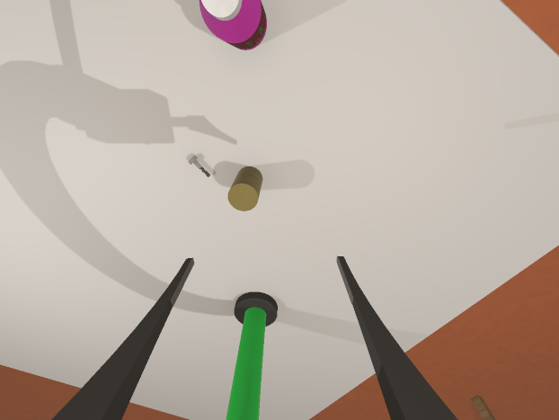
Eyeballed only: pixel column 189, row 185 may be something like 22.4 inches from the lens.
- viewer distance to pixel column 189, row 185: 15.6 inches
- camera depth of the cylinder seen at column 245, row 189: 12.6 inches
